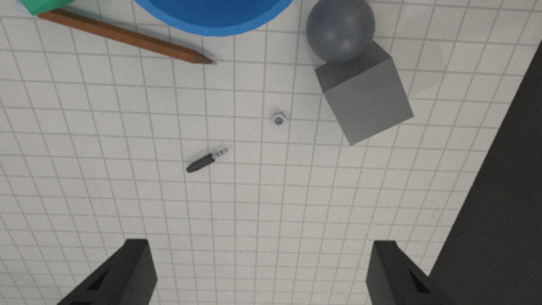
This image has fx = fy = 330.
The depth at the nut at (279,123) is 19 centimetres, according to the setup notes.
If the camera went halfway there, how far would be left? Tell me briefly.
That comes to 9.5 centimetres.
